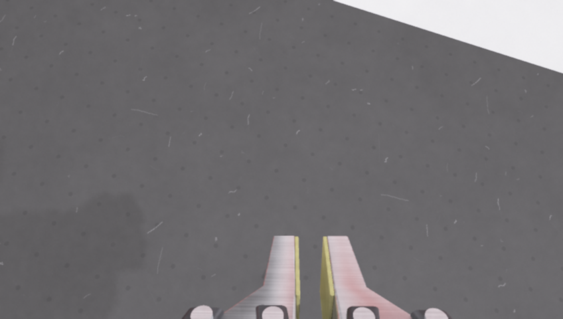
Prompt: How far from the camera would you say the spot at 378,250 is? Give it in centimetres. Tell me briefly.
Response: 27.2 cm, roughly.

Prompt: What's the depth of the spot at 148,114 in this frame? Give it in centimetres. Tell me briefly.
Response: Roughly 29.7 cm.

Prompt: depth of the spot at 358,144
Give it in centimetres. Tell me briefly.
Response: 30 cm, roughly.

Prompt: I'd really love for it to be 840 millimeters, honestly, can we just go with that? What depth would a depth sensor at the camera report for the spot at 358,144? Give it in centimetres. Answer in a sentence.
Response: I'd say 30 cm.

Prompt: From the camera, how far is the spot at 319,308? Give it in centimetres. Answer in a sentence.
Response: It's about 25.6 cm away.

